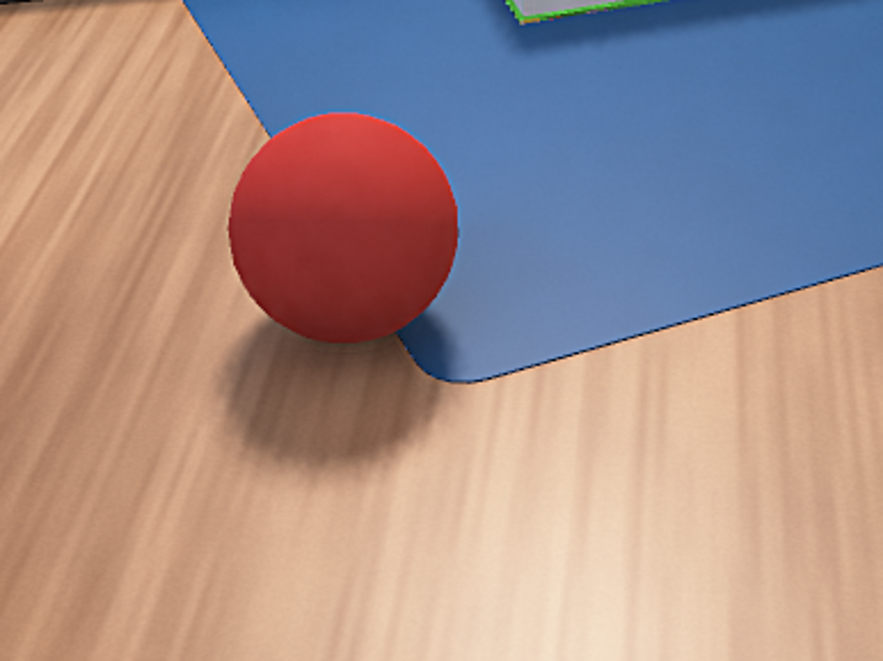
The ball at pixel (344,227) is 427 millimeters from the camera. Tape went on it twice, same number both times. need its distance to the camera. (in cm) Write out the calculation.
Distance ≈ 42.7 cm (your figure)
No estimate is needed, so the answer is 42.7 cm.
